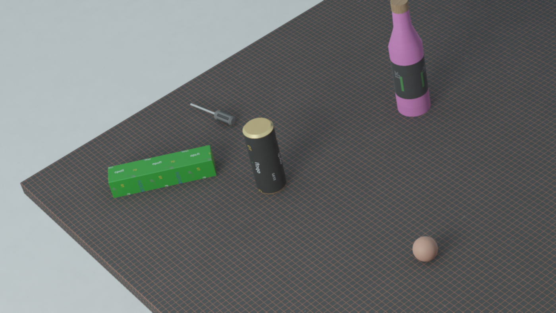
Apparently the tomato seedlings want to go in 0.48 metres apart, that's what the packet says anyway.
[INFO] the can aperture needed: 0.05 metres.
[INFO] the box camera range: 2.28 metres.
